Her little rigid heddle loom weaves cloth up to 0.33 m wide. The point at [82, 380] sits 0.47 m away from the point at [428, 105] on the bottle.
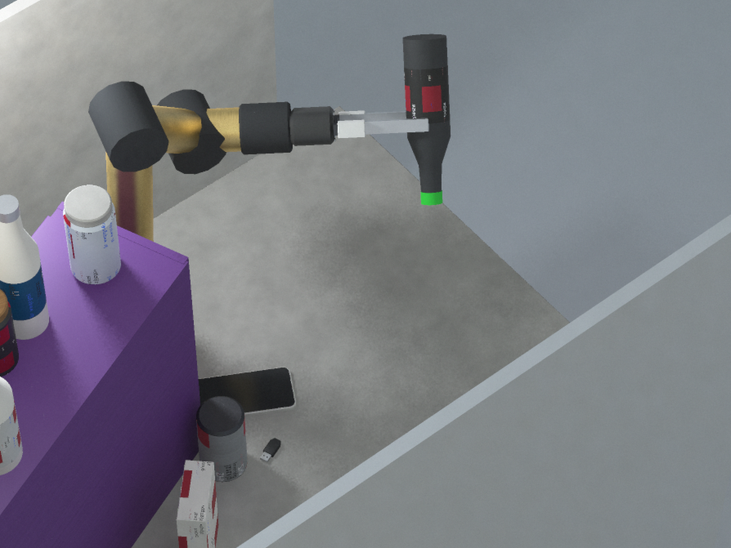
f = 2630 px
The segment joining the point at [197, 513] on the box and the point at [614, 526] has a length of 0.4 m.
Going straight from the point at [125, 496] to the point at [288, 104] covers 0.42 m.
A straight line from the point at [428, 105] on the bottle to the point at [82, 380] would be 0.47 m long.
